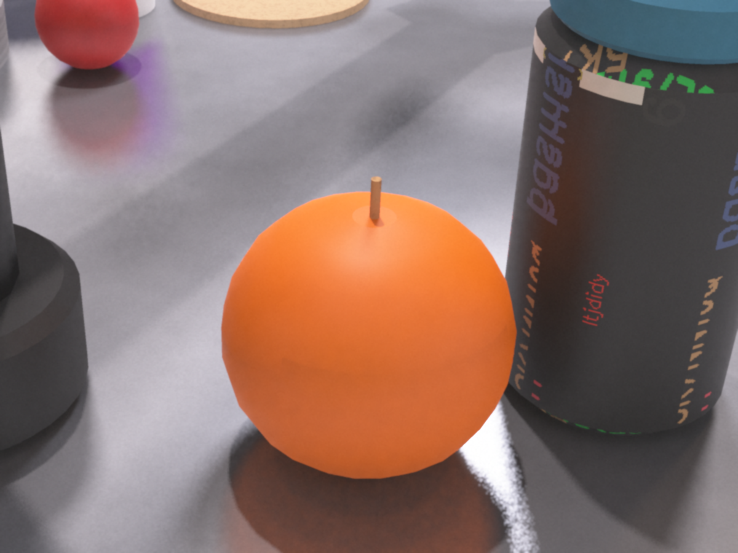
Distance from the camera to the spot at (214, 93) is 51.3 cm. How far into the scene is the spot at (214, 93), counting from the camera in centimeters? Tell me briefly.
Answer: From what you told me, 51.3 cm.
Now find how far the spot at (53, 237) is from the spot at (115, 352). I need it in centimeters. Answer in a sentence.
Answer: I get 7 cm.
